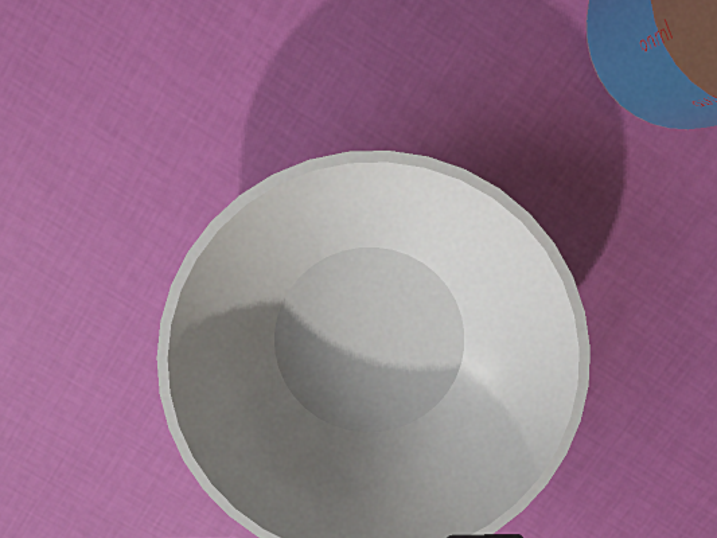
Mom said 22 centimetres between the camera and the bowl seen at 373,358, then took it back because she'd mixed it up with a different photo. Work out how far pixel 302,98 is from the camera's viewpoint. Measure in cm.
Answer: 18.4
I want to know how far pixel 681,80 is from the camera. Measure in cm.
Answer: 14.6
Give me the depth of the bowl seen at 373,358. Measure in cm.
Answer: 19.1
